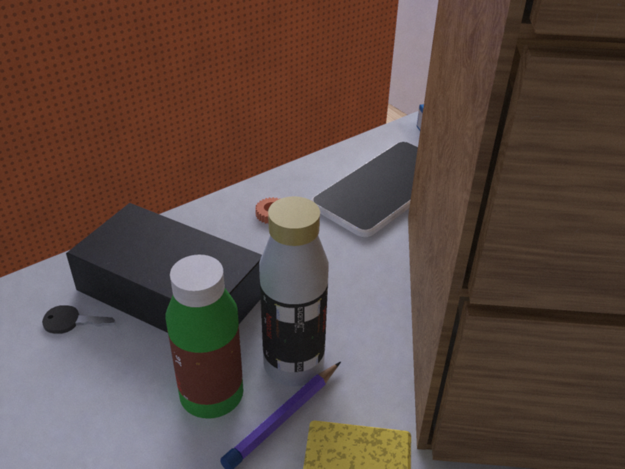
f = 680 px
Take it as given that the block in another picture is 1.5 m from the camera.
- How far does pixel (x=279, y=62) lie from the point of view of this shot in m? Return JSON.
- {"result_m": 1.066}
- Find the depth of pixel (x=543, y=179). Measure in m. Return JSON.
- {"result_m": 0.279}
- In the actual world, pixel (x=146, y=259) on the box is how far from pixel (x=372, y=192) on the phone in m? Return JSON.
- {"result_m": 0.221}
